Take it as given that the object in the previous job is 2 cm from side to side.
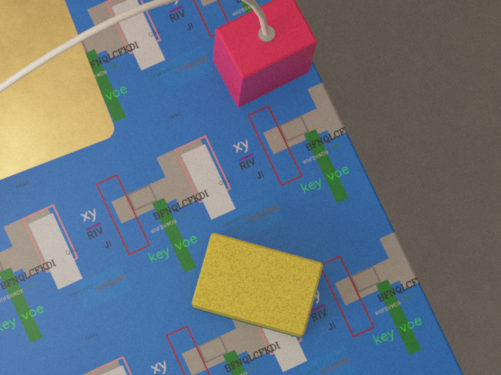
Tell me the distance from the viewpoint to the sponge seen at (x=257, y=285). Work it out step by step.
Physical span ≈ 7.5 cm
Opposite edges: (246, 323), (267, 248)
Apparent span = √((267 - 246)² + (323 - 248)²) = 78 px
Focal length ≈ 2400 px
Distance from the camera = focal length · physical span / apparent span = 2400 · 7.5 / 78 = 230.8 cm
